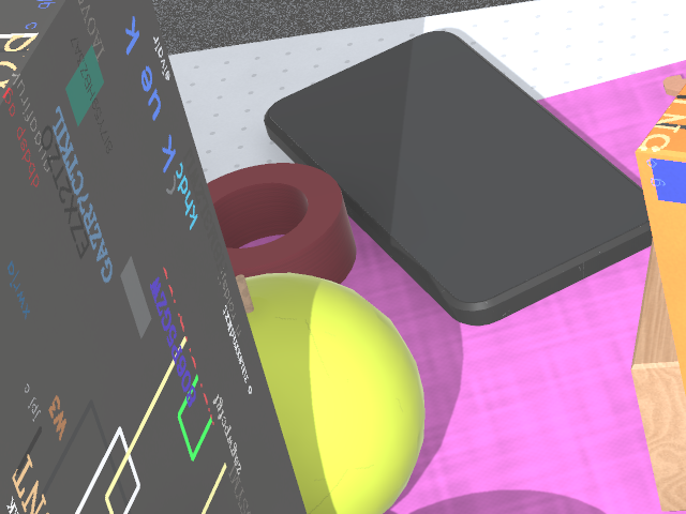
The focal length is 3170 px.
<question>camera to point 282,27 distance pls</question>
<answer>241 centimetres</answer>
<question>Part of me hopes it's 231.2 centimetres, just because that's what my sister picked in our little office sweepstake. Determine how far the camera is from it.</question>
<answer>241 centimetres</answer>
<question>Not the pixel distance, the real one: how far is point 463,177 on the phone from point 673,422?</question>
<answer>16.7 centimetres</answer>
